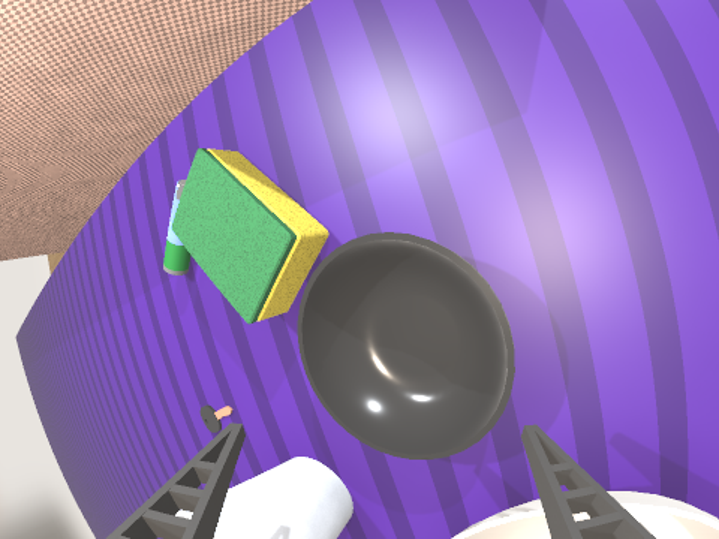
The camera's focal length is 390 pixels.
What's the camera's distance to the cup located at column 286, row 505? 19.9 centimetres or so.
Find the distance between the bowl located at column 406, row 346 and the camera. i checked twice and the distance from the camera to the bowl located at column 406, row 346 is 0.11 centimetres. Roughly 19.5 centimetres. The 0.11 centimetres figure must have the wrong number or unit.
